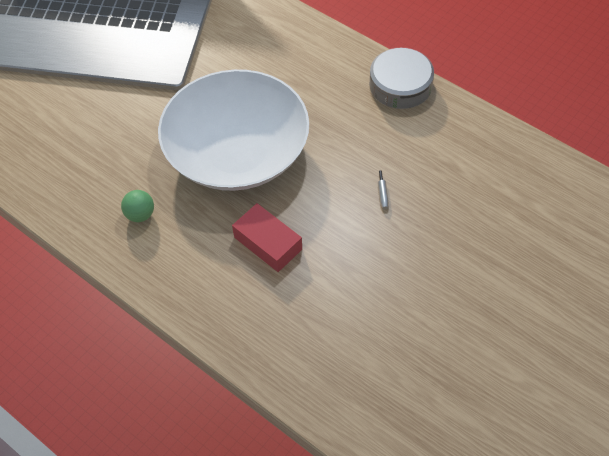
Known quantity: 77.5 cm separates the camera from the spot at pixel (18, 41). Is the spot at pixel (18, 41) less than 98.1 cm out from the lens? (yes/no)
yes
